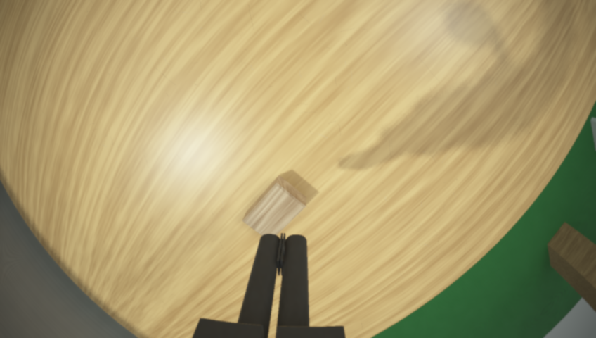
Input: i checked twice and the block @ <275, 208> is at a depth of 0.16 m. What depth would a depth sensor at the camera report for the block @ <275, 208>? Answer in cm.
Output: 16cm
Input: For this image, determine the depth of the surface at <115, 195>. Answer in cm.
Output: ~18.3cm
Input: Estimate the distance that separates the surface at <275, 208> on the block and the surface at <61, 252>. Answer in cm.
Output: ~34.2cm
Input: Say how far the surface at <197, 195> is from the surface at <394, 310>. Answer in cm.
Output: ~22.2cm
